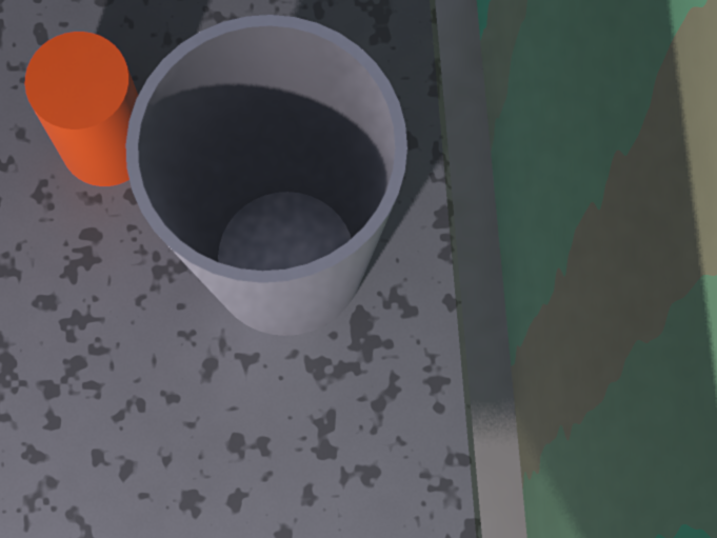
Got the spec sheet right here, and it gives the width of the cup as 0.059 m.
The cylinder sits 0.368 m from the camera.
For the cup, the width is 0.059 m.
